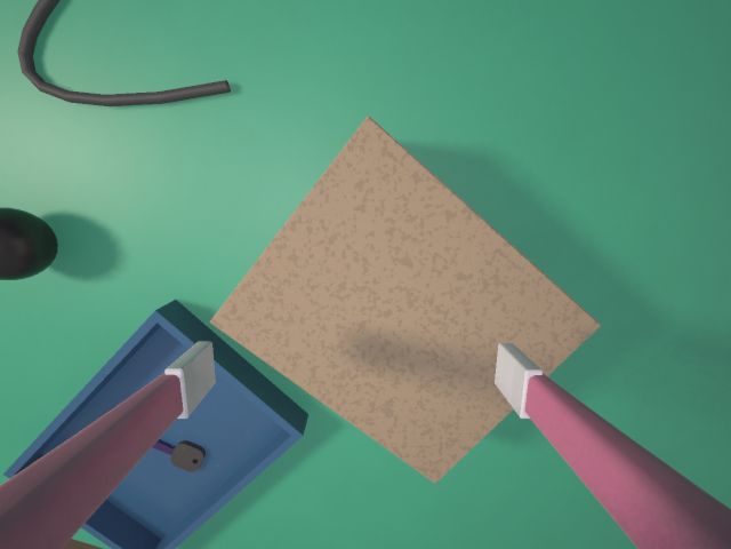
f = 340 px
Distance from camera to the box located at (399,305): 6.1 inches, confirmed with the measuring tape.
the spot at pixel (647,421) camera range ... 9.2 inches
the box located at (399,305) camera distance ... 6.1 inches
